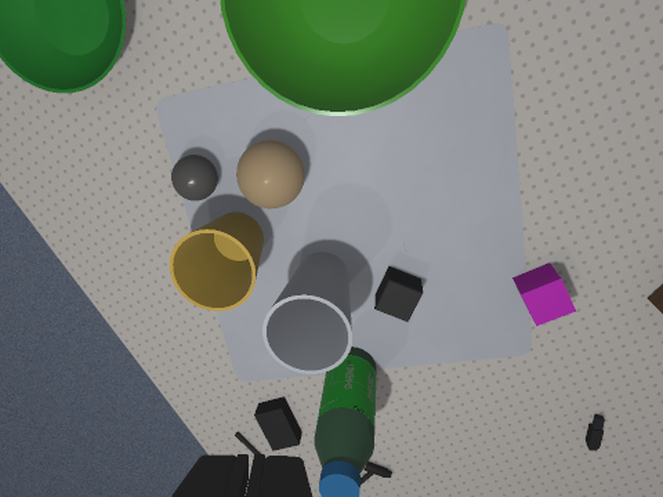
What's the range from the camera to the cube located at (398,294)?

457 mm

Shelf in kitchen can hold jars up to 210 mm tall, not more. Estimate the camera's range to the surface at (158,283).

513 mm

